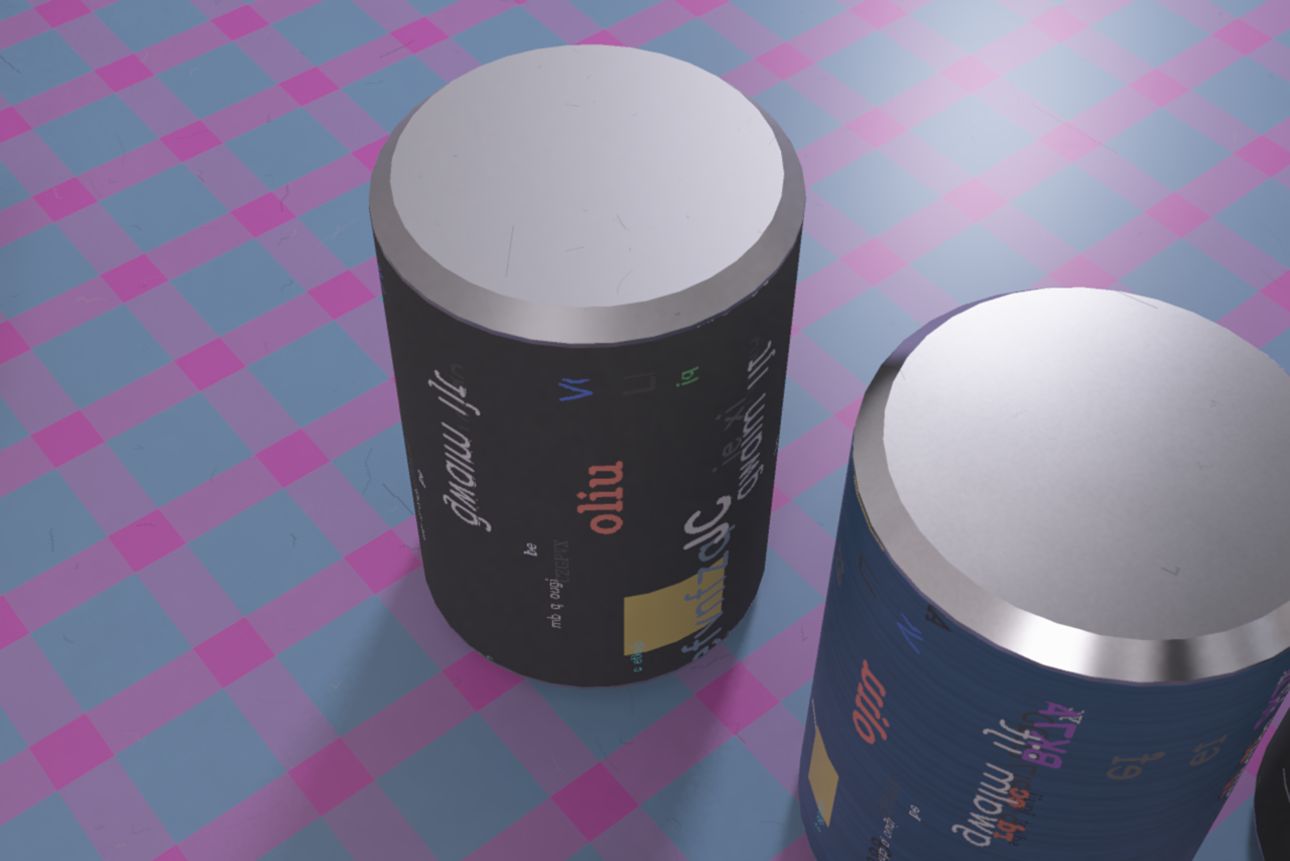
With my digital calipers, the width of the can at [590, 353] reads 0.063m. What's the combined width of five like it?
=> It works out to 0.315m.
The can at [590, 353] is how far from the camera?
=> 0.24m.
